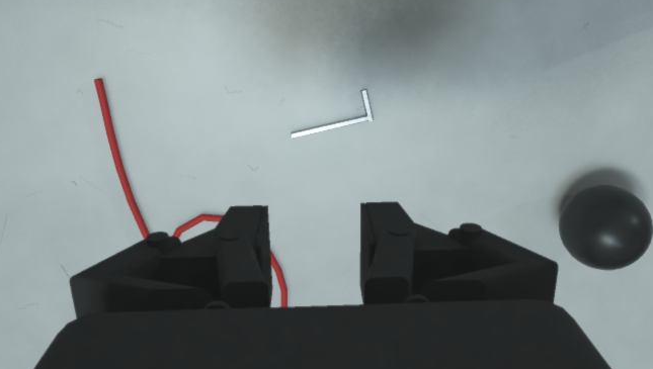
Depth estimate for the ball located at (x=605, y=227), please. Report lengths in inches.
10

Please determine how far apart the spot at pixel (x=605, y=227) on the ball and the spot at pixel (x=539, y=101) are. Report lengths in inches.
2.5

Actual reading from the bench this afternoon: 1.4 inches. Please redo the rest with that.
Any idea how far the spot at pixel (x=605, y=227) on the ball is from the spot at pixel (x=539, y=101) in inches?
1.4

